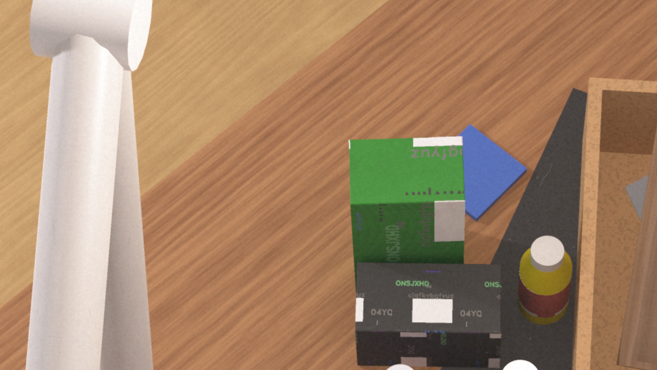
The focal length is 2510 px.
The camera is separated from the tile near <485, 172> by 2.4 metres.
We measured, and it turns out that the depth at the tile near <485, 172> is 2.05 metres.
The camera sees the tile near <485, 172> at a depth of 2.05 metres.
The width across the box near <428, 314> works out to 0.11 metres.
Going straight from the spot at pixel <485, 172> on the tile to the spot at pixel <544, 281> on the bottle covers 0.15 metres.
